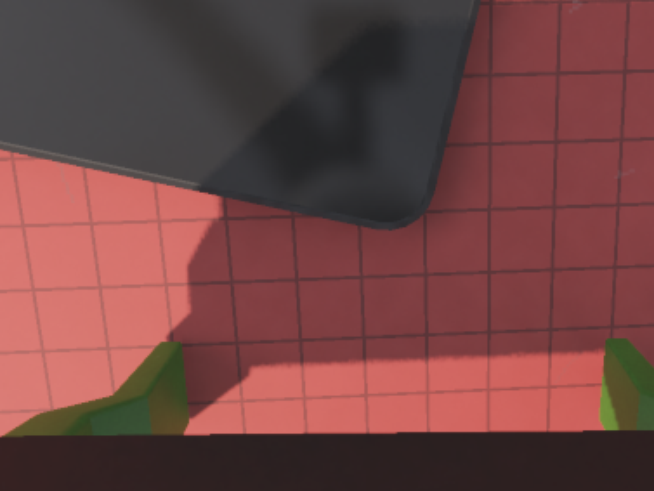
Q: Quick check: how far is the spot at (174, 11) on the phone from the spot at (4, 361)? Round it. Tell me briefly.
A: Close to 8 centimetres.
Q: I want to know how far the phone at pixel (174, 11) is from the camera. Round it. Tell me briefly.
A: Roughly 14 centimetres from the viewpoint.
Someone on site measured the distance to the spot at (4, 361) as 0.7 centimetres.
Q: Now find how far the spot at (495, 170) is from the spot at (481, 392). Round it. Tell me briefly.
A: Close to 5 centimetres.
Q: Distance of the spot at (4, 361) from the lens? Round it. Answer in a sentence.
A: Roughly 17 centimetres. The 0.7 centimetres figure must have the wrong number or unit.
